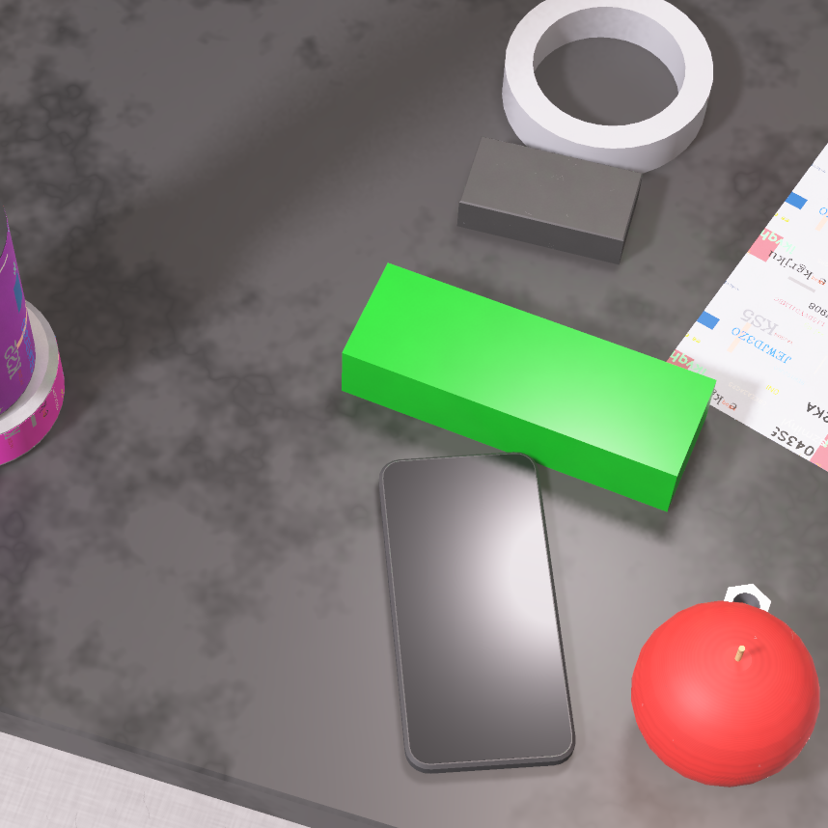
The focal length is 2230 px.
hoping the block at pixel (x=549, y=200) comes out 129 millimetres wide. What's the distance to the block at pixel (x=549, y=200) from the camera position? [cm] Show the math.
True size ≈ 4.6 cm
Edge pixels: (538, 244), (559, 155)
Size in pixels = √((559 − 538)² + (244 − 155)²) = 91 px
Distance from the camera = focal length × true size / size in pixels = 2230 × 4.6 / 91 = 112.7 cm
